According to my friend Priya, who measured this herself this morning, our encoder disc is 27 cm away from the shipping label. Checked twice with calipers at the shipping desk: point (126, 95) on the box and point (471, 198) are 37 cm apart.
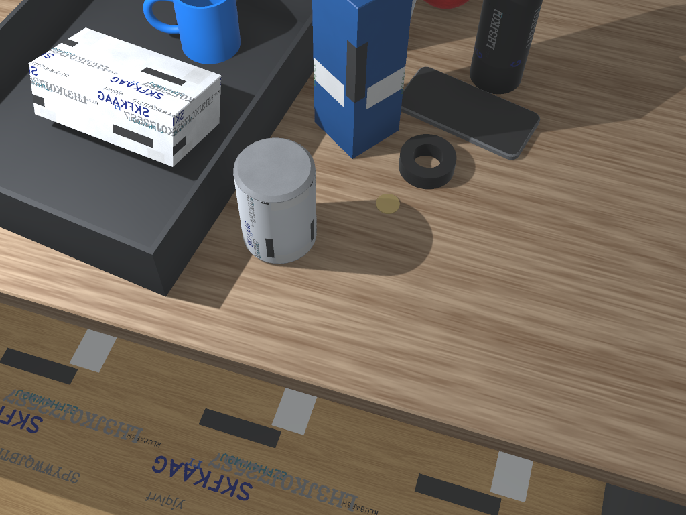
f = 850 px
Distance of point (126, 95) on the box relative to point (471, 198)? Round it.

37 cm

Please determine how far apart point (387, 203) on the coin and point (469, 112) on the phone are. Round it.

15 cm

